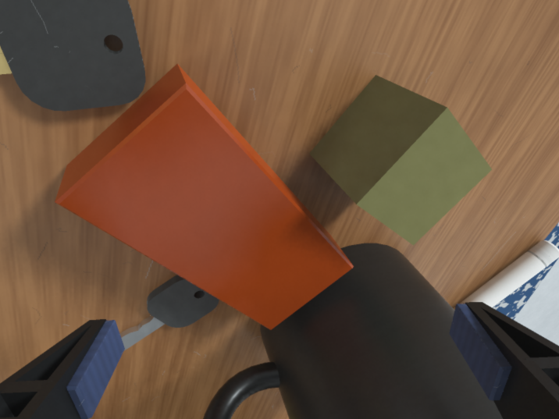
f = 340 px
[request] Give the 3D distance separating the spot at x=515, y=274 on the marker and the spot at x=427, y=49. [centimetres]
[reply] 15.5 cm
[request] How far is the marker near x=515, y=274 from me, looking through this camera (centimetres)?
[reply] 19.9 cm
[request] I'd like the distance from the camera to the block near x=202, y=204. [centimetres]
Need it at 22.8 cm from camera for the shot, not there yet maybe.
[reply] 8.9 cm
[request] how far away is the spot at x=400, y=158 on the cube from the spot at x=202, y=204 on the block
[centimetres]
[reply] 5.2 cm
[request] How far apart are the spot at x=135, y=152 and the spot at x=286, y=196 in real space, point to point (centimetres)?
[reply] 4.1 cm
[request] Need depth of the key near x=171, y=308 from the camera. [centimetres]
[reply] 12.9 cm
